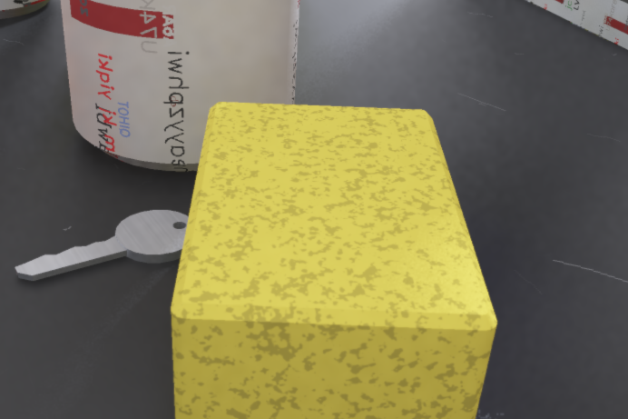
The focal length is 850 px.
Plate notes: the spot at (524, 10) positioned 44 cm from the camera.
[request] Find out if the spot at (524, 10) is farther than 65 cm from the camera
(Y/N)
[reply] N
